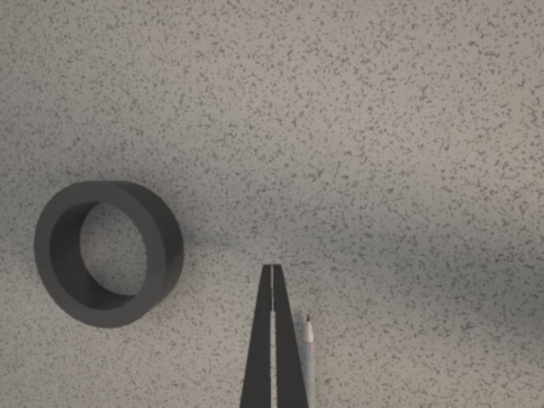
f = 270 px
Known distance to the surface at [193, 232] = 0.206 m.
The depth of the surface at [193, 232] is 0.206 m.
